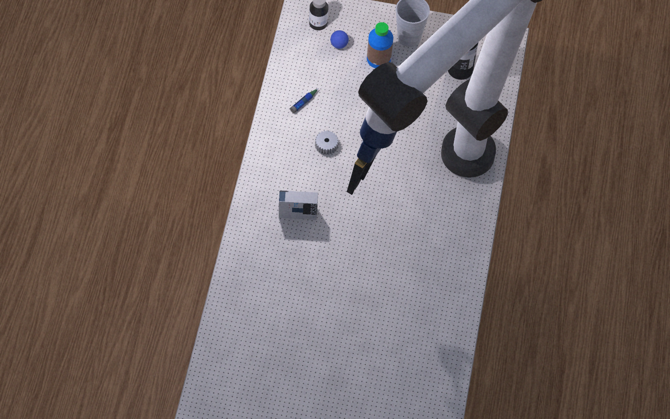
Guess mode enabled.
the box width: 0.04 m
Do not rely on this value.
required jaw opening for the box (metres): 0.08
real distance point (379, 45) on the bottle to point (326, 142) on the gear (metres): 0.26
